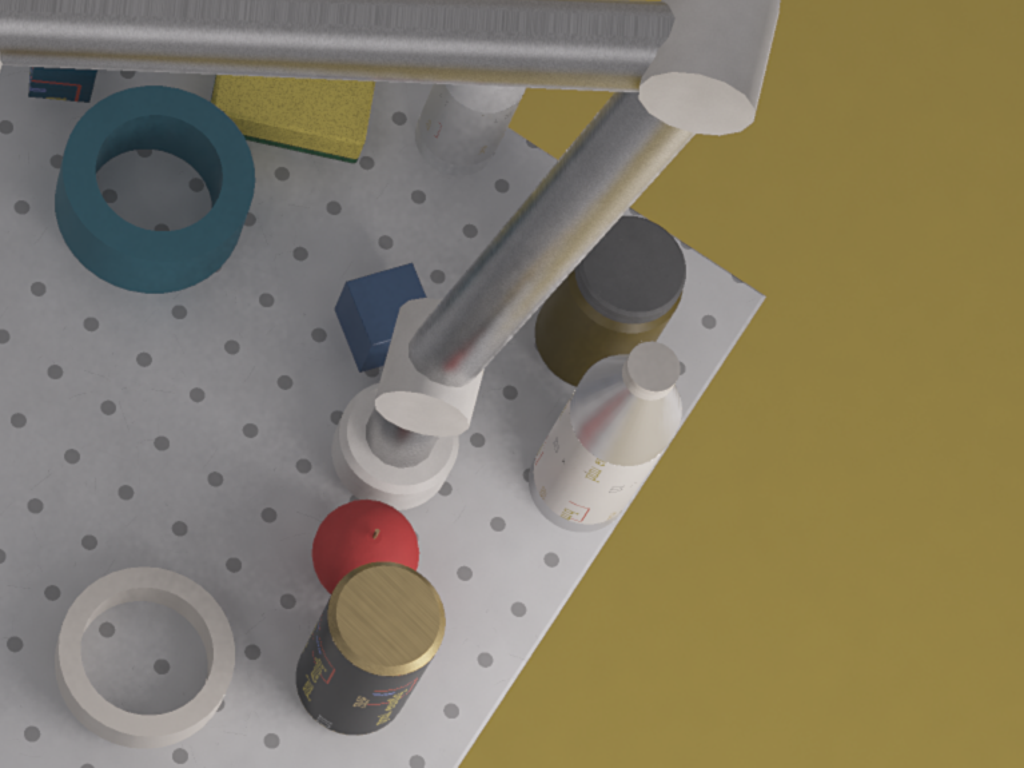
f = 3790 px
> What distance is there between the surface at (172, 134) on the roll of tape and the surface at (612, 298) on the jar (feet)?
1 foot
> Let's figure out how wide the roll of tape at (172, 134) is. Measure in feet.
0.4 feet
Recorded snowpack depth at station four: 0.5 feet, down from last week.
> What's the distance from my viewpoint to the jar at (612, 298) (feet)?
7.2 feet
